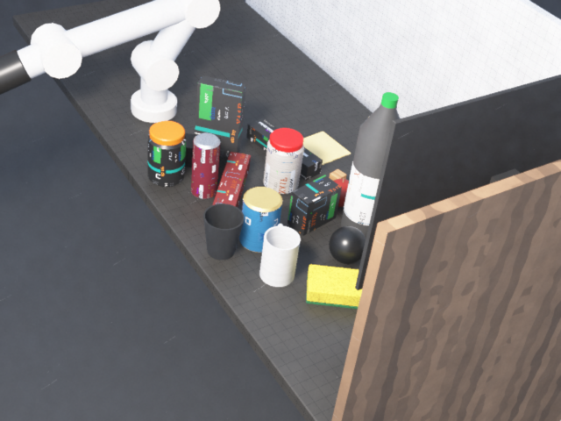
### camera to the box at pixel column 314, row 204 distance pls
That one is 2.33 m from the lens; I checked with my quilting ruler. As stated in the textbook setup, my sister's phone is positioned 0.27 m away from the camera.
2.33 m

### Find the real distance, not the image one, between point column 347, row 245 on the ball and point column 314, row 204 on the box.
Approximately 0.16 m

